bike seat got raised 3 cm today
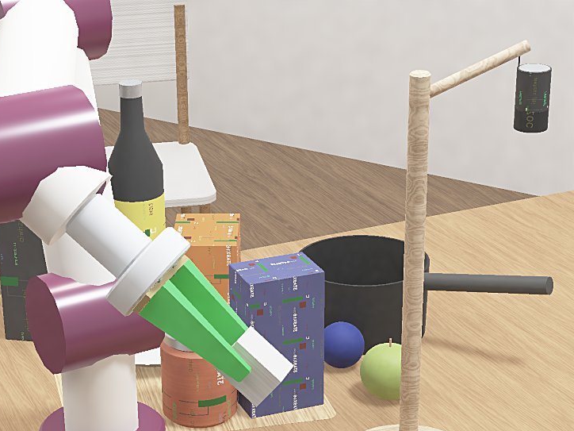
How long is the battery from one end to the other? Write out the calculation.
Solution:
Depth ≈ 145.8 cm
Edge pixels: (529, 133), (534, 64)
Size in the image = √((534 − 529)² + (133 − 64)²) = 69 px
Focal length ≈ 1500 px
Real size = depth × size in the image ÷ focal length = 145.8 × 69 ÷ 1500 = 6.7 cm
